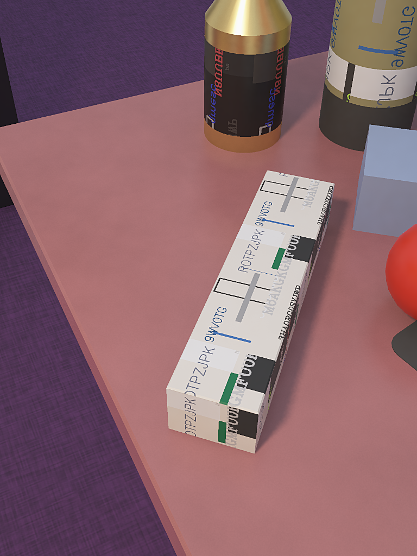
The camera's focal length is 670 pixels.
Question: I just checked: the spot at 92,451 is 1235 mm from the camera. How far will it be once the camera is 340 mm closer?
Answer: That would be 895 mm.

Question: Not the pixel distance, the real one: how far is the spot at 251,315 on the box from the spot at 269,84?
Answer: I get 217 mm.

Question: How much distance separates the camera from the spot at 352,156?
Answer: The camera is 538 mm from the spot at 352,156.

